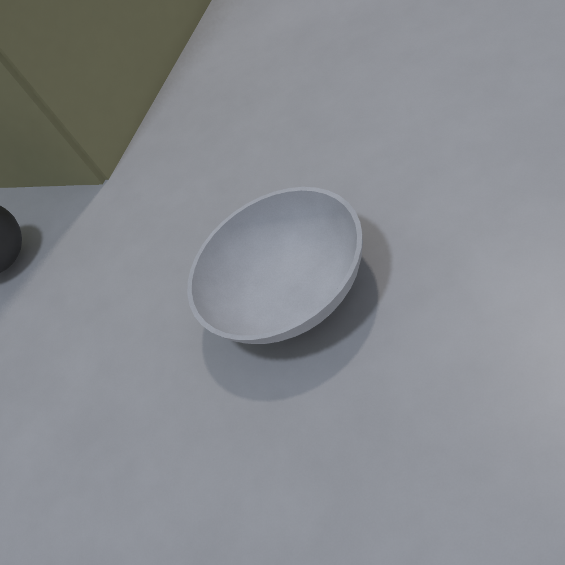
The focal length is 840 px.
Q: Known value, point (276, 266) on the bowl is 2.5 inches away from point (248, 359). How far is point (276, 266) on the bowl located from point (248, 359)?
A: 2.5 inches
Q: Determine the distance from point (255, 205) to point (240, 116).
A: 5.5 inches
